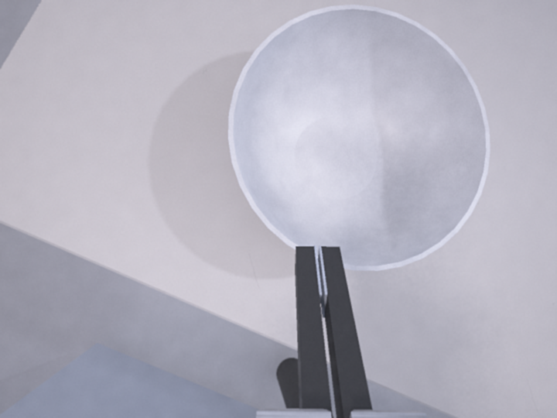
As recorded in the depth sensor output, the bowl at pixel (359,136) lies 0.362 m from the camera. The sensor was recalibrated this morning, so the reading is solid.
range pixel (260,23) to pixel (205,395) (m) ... 1.177
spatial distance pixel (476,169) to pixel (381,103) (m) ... 0.114
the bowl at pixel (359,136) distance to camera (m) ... 0.362
